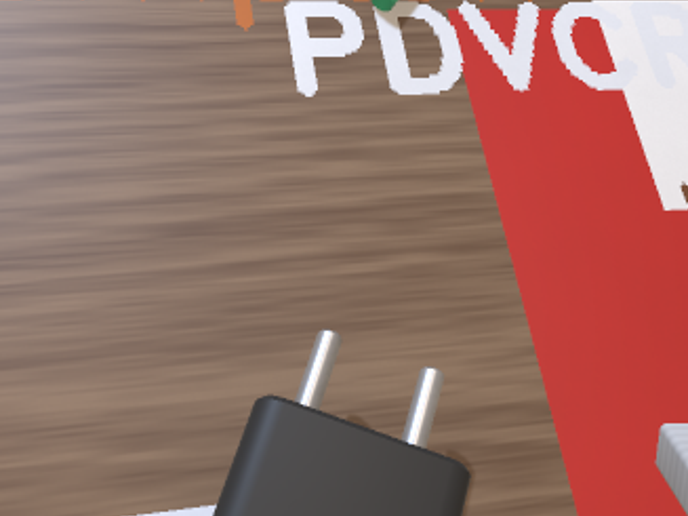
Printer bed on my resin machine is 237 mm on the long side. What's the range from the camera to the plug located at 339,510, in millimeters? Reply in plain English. In camera coordinates, the plug located at 339,510 has a depth of 124 mm.
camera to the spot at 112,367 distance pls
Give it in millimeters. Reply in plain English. Relative to the camera, the spot at 112,367 sits at a depth of 152 mm.
